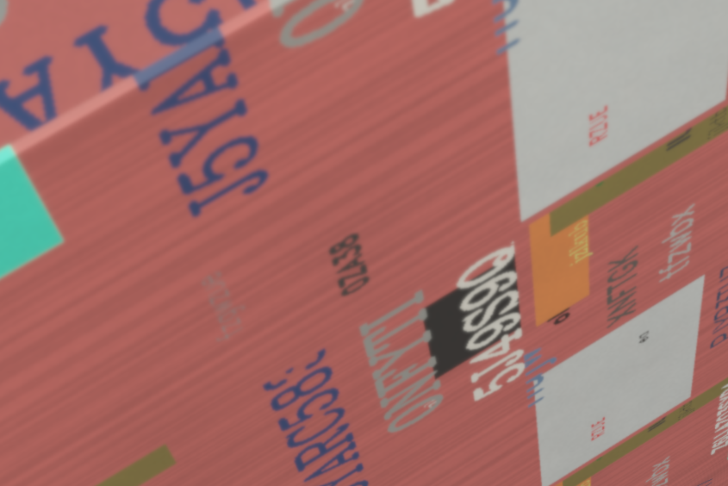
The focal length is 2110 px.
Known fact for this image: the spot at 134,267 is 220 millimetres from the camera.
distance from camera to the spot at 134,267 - 220 millimetres
